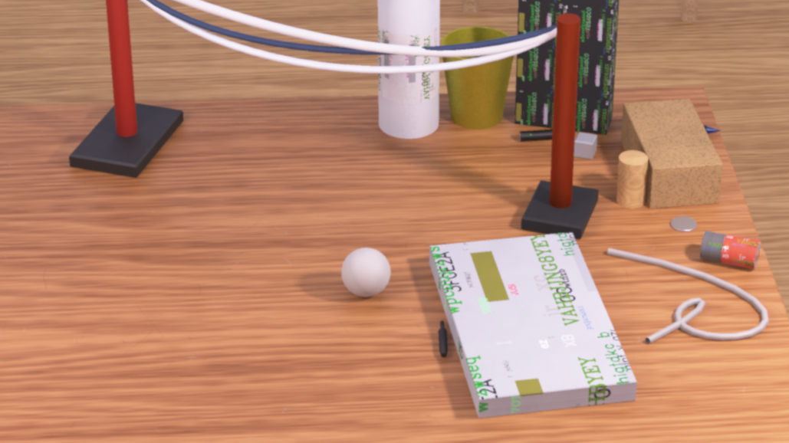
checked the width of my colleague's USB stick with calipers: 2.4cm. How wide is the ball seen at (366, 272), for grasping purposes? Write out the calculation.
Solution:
Distance ≈ 181.6 cm
Opposite edges: (341, 272), (389, 272)
Size in pixels = 389 − 341 = 48 px
Focal length ≈ 2100 px
Physical size = distance × size in pixels / focal length = 181.6 × 48 / 2100 = 4.2 cm
